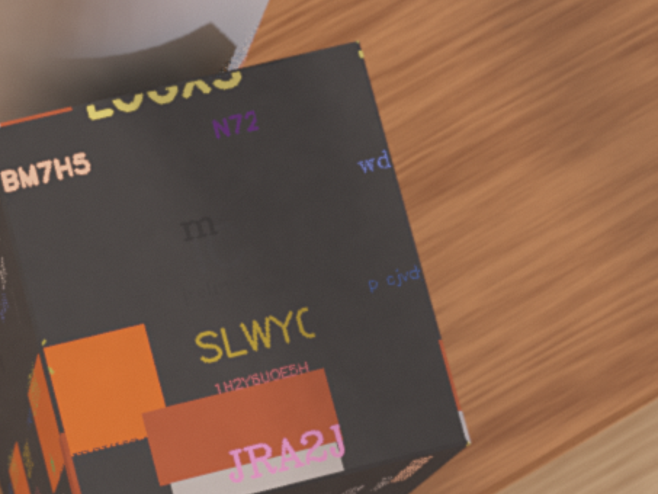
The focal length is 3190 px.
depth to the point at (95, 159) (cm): 58.1
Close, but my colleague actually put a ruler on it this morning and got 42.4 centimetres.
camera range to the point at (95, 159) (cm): 42.4
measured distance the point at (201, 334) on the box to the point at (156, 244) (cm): 1.3
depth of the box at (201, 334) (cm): 42.1
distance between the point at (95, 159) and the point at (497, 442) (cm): 17.3
